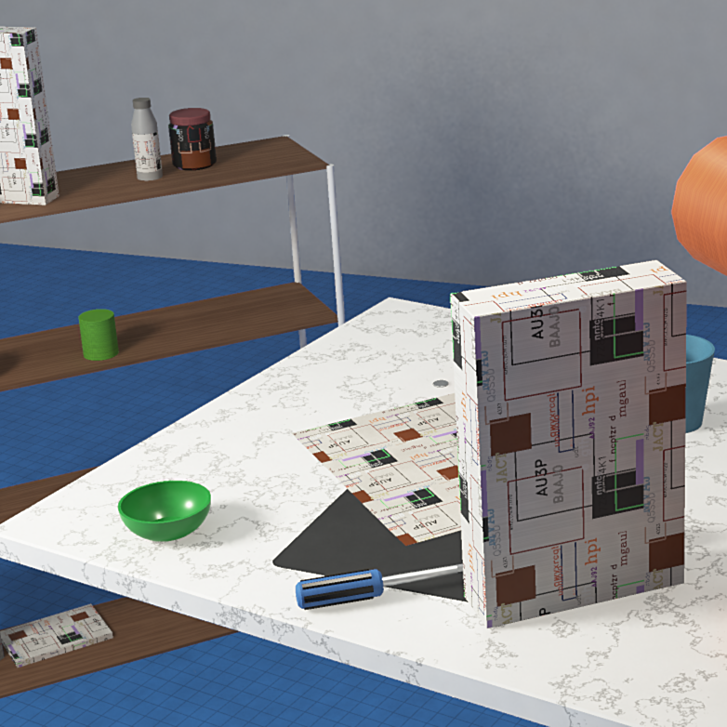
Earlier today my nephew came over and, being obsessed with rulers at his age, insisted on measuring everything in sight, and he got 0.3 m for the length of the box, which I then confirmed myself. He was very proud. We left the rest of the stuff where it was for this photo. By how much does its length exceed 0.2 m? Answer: 0.1 m.
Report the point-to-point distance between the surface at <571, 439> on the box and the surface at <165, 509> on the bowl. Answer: 0.47 m.
